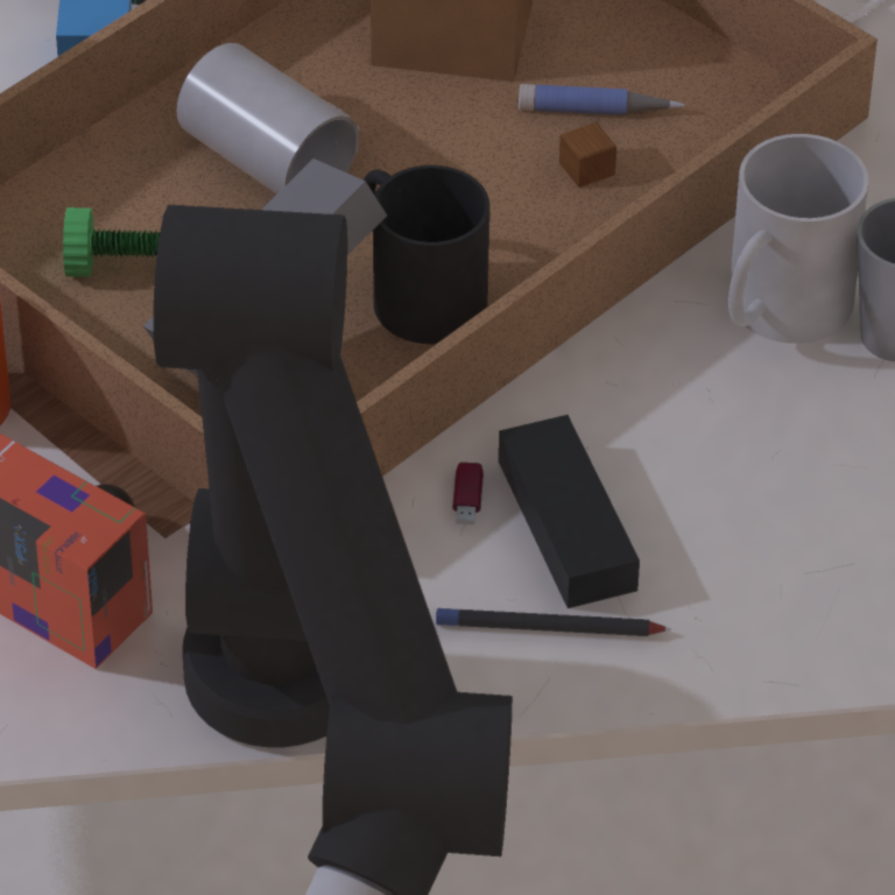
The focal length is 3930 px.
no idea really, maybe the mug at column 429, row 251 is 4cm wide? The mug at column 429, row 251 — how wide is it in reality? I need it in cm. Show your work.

Depth ≈ 264.6 cm
Endpoints: (373, 258), (488, 250)
Span in the image = √((488 - 373)² + (258 - 250)²) = 115 px
Physical span = depth × span in the image / focal length = 264.6 × 115 / 3930 = 7.7 cm
